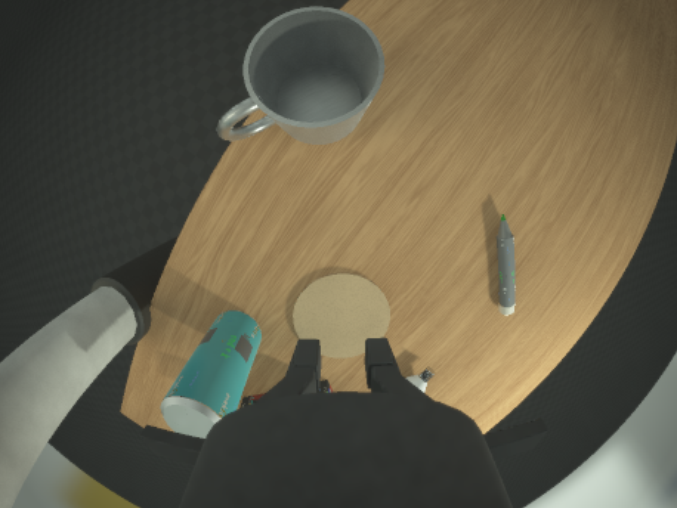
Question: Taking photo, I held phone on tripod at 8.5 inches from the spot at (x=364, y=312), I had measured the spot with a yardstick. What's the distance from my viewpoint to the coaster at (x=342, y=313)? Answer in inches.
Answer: 8.5 inches.

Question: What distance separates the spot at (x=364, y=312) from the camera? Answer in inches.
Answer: 8.5 inches.

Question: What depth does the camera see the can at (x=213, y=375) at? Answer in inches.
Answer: 5.5 inches.

